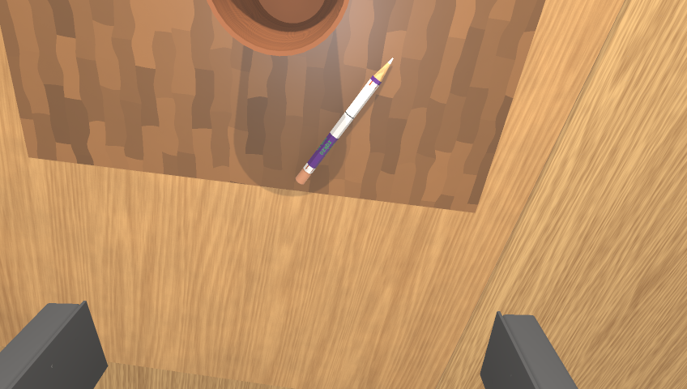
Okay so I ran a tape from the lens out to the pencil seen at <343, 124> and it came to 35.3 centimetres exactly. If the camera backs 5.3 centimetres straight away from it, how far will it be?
40.6 centimetres

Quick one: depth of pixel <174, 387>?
152.6 centimetres

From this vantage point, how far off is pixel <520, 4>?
32.1 centimetres

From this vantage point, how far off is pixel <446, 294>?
45.2 centimetres

